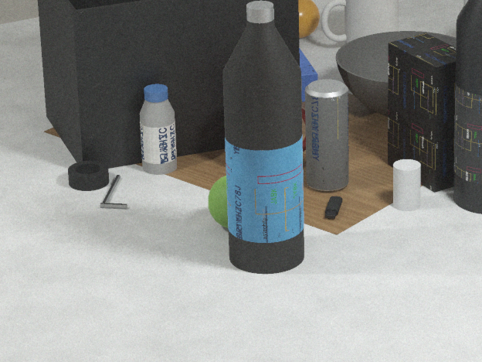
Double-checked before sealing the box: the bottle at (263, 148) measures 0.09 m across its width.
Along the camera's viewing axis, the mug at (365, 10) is 2.9 m out.
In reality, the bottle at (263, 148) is 0.09 m wide.
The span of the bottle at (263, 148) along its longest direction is 0.33 m.
